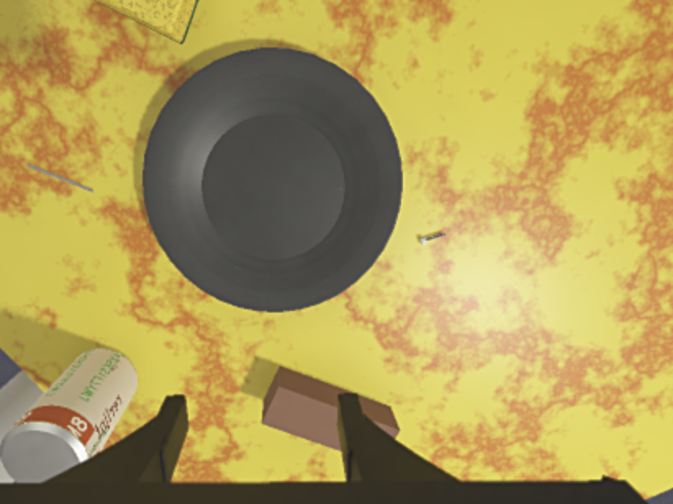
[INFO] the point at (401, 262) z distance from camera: 403 millimetres
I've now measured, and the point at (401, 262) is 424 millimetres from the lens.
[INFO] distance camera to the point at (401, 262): 424 millimetres
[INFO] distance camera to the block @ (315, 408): 409 millimetres
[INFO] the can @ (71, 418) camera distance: 305 millimetres
